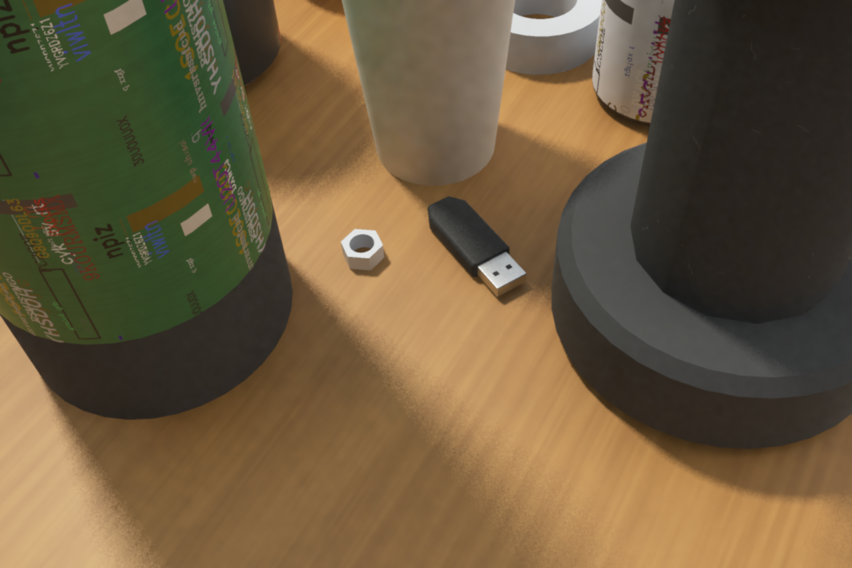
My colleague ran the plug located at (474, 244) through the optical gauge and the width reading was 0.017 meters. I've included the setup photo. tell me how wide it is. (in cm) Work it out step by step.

Actual size ≈ 1.7 cm (from the question)
There's nothing to calculate: the width is 1.7 cm.
